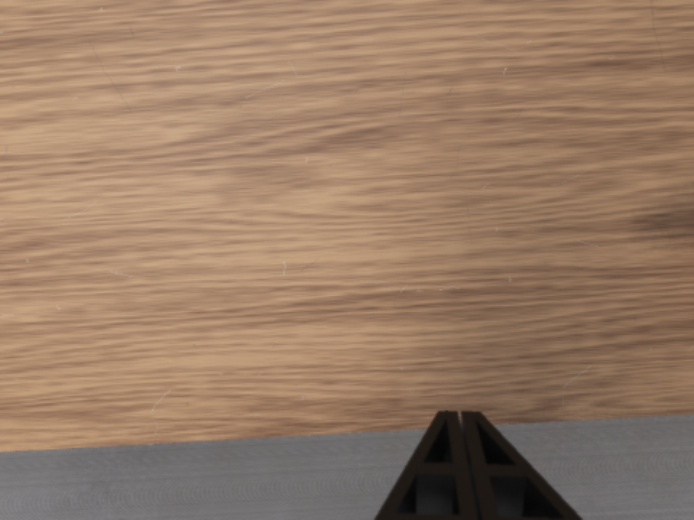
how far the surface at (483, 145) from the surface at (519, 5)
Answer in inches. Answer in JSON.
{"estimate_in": 1.9}
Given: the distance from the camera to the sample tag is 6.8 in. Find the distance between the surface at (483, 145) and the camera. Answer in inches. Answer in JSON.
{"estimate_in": 6.8}
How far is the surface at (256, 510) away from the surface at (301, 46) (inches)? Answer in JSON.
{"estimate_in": 21.3}
